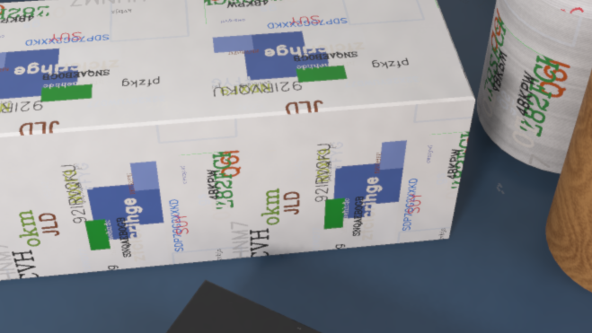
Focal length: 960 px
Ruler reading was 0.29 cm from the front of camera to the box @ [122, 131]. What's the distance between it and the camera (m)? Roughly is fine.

I think there's been a mix-up: it looks like 0.29 m, not 0.29 cm.

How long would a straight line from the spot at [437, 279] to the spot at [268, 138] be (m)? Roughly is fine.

0.08 m

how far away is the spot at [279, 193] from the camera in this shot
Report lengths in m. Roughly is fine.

0.32 m

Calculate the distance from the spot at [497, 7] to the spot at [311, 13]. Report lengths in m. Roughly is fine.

0.07 m

